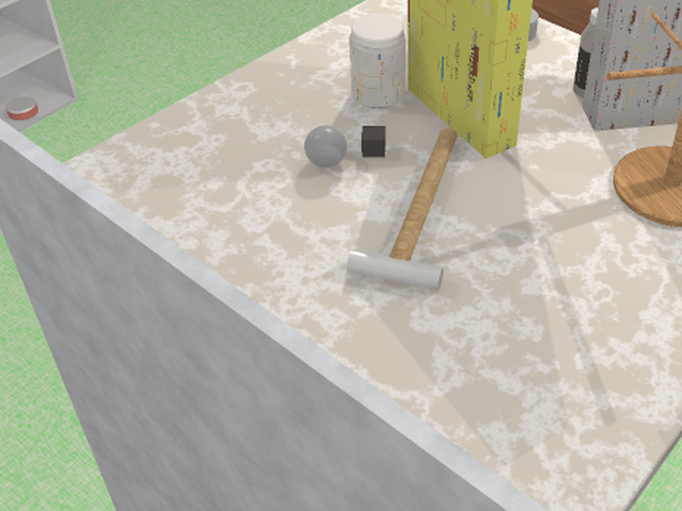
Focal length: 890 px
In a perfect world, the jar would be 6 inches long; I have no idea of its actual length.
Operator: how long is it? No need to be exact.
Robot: Around 5 inches long.
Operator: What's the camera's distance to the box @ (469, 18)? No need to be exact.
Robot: It's 45 inches away.
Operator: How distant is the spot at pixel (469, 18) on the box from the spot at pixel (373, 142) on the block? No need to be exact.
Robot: roughly 8 inches
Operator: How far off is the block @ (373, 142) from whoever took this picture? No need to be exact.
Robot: The depth is 47 inches.
